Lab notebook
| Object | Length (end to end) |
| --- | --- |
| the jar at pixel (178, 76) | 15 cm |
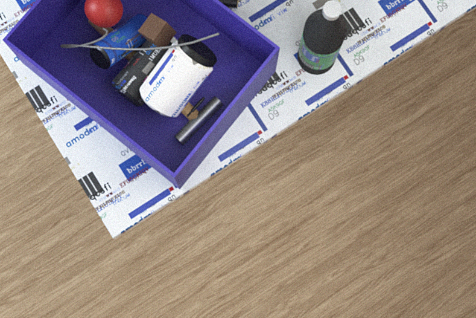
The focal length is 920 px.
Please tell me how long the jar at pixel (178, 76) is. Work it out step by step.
Physical span = 15.0 cm (your figure)
So the length is 15.0 cm.
